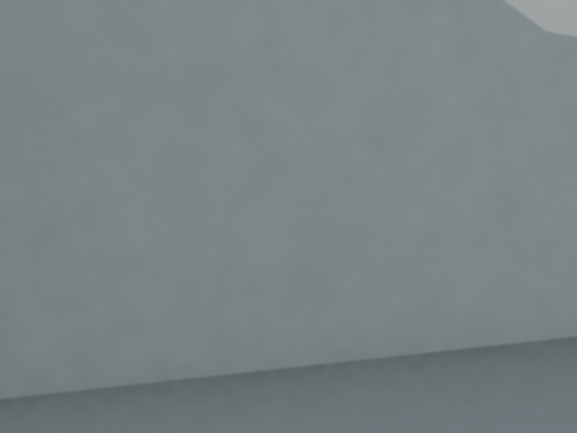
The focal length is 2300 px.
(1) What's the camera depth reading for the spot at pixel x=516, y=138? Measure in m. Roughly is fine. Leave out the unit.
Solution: 3.4
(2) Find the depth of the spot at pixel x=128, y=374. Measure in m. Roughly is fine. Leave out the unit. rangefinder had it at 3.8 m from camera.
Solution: 3.8
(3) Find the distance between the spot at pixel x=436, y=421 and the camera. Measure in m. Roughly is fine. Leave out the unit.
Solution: 3.4
